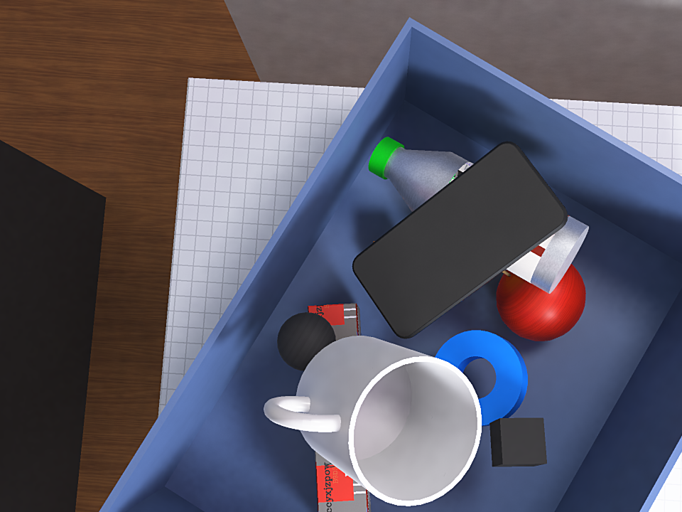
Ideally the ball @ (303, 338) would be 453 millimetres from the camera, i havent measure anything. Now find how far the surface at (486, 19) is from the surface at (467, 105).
Looks like 315 millimetres.
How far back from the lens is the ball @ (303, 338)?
Looks like 565 millimetres.
